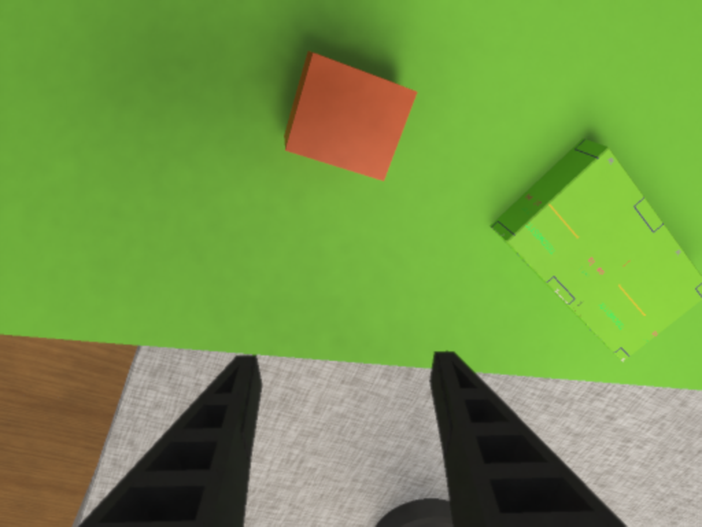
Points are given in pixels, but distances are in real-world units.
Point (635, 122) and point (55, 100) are 32.9 cm apart.
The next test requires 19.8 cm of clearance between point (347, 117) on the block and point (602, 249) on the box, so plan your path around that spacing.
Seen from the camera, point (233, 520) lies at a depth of 8.7 cm.
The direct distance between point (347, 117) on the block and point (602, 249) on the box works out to 18.4 cm.
